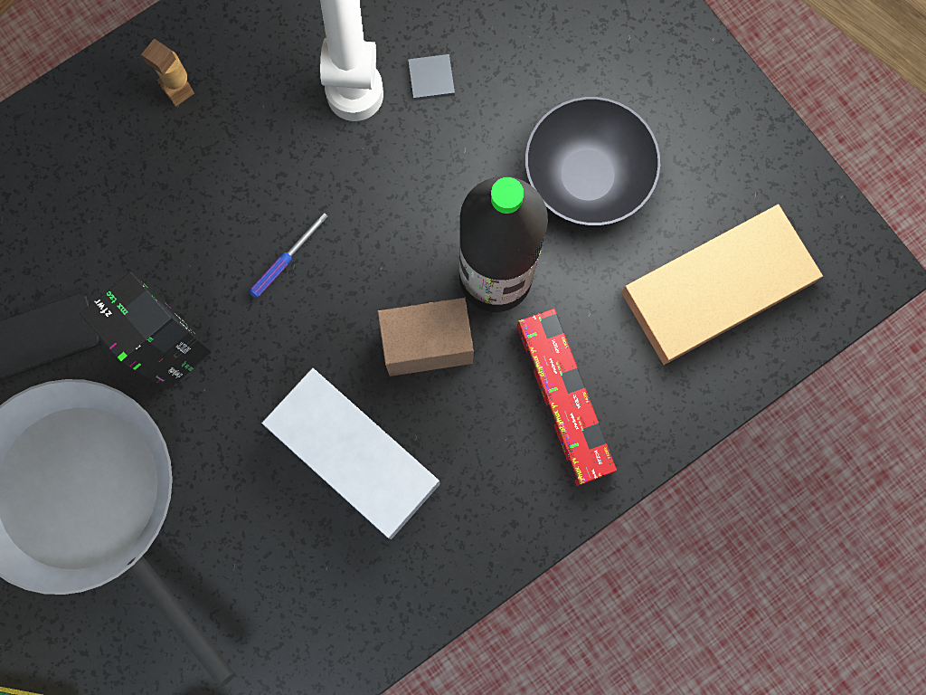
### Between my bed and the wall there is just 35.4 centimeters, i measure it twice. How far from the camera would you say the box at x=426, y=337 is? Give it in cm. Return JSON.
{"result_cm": 124.2}

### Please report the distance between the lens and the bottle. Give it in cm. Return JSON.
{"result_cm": 108.4}

